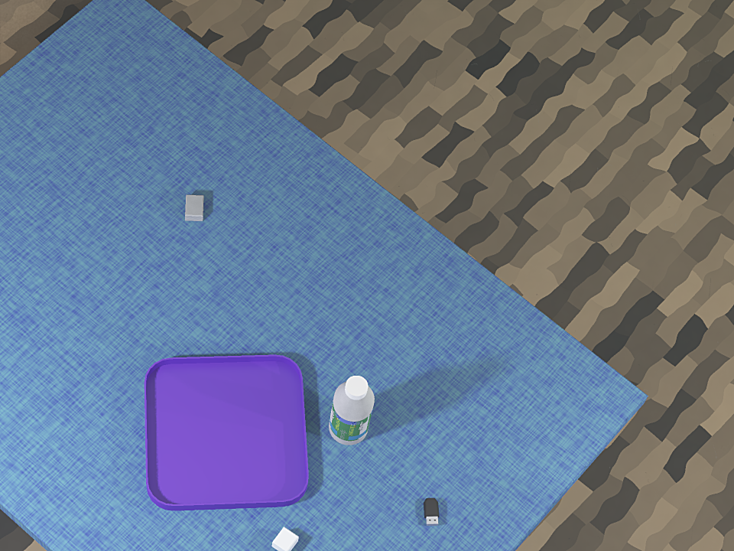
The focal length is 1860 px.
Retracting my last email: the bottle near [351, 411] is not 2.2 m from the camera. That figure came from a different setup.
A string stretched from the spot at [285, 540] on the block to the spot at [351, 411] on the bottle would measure 0.2 m.
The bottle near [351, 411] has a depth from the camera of 2.5 m.
